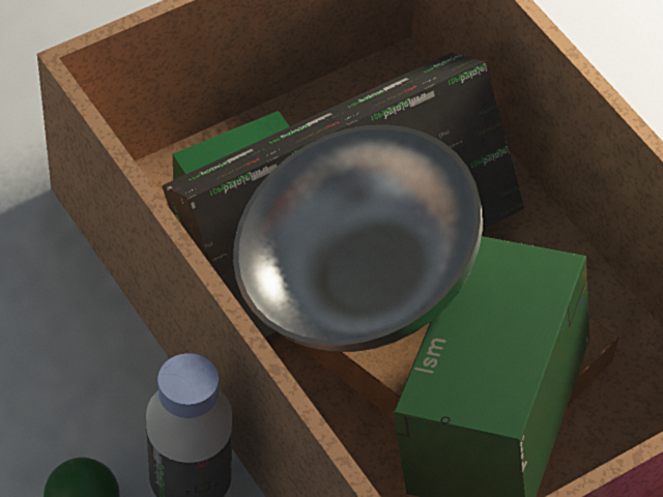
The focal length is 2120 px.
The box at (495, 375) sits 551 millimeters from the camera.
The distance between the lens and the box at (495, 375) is 551 millimeters.
